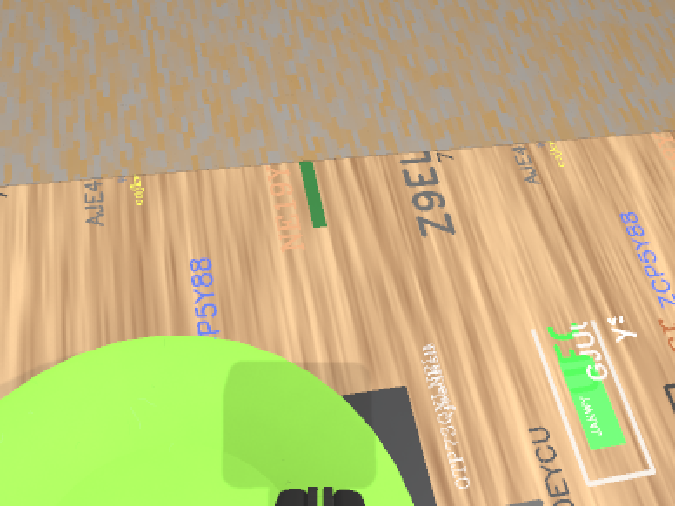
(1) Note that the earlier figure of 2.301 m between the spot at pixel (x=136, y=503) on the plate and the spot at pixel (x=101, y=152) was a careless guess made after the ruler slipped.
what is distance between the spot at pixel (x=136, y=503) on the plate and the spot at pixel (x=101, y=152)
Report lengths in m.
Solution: About 1.121 m
